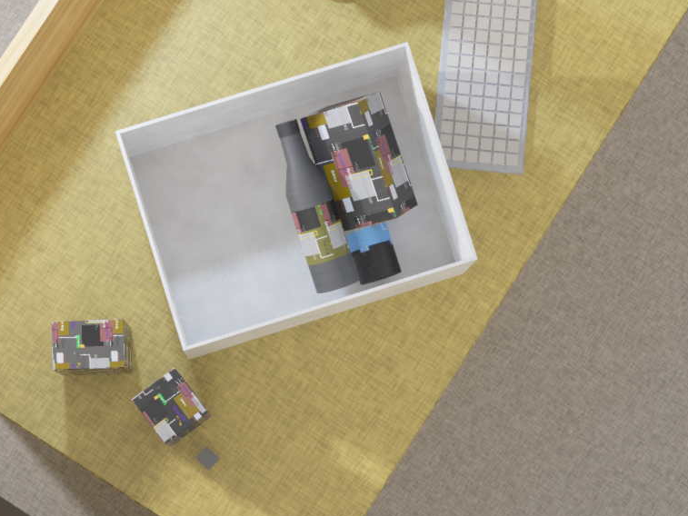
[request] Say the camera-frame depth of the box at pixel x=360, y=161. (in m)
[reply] In camera coordinates, the box at pixel x=360, y=161 has a depth of 2.94 m.
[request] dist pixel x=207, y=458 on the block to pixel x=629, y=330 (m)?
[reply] Measured in 3D, the distance from pixel x=207, y=458 on the block to pixel x=629, y=330 is 1.21 m.
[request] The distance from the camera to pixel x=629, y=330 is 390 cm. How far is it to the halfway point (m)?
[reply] That comes to 1.95 m.
